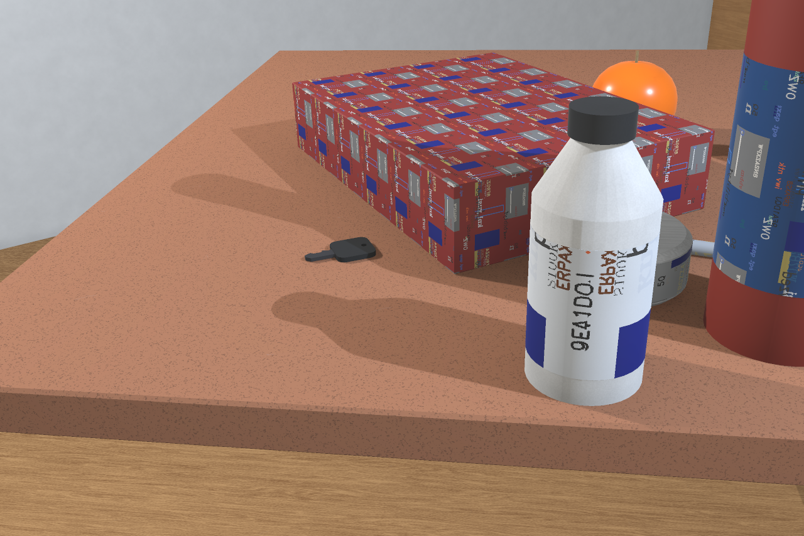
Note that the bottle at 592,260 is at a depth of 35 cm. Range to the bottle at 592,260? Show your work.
Depth = 35.0 cm (from the question)
There's nothing to calculate: the depth is 35.0 cm.
